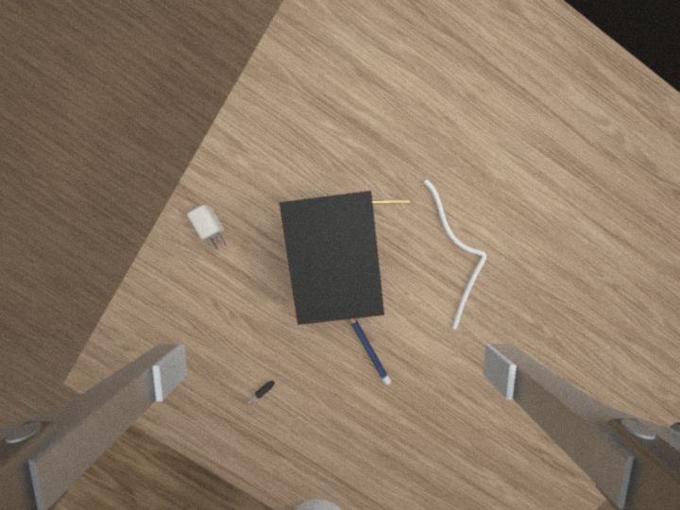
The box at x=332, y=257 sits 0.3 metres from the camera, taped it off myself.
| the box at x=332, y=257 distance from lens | 0.3 metres |
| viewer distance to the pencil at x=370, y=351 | 0.393 metres |
